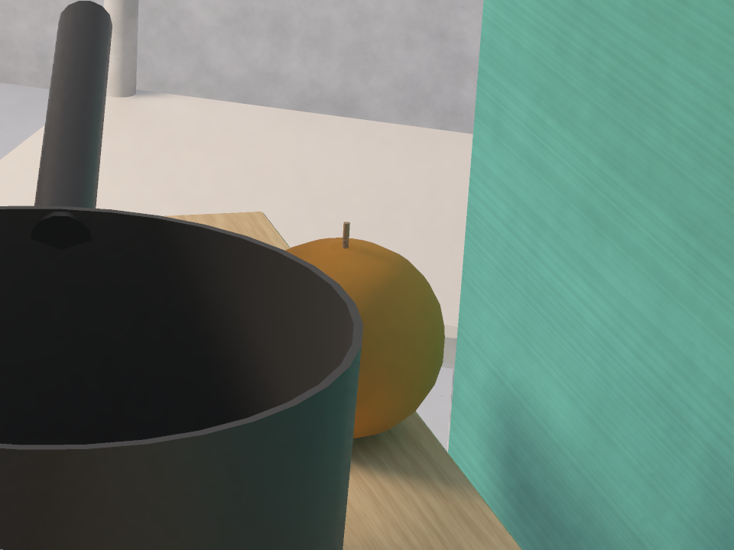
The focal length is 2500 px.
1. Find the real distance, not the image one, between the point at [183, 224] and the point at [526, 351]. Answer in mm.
369 mm.
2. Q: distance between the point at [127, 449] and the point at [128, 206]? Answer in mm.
1114 mm.
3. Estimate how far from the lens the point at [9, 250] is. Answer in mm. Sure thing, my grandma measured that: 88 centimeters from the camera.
880 mm.
